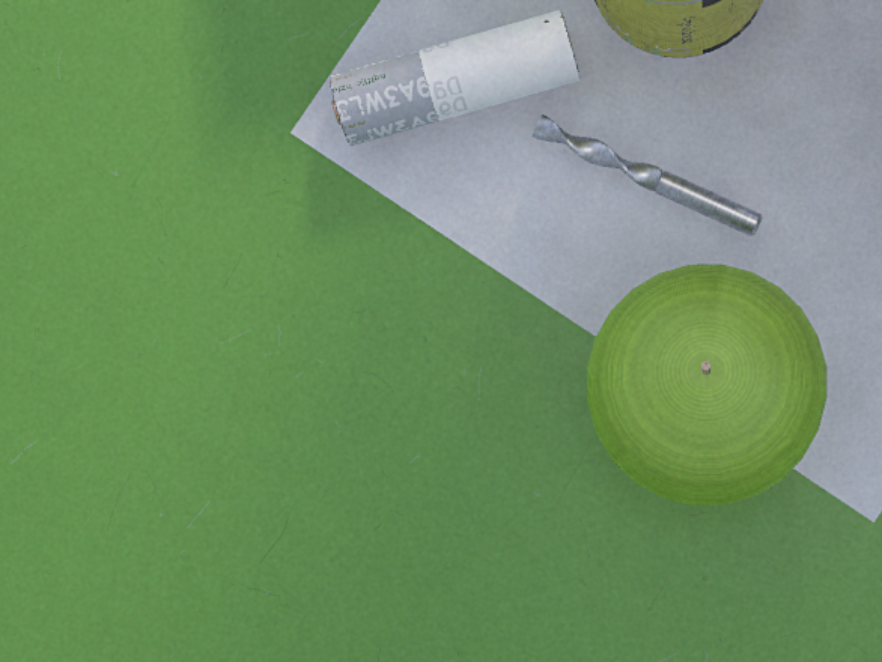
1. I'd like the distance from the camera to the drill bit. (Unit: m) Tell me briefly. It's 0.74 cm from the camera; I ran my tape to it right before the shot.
Roughly 0.74 m. The 0.74 cm figure must have the wrong number or unit.
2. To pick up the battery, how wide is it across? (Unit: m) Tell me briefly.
Close to 0.02 m.
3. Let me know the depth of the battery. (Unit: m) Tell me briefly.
Estimated at 0.728 m.
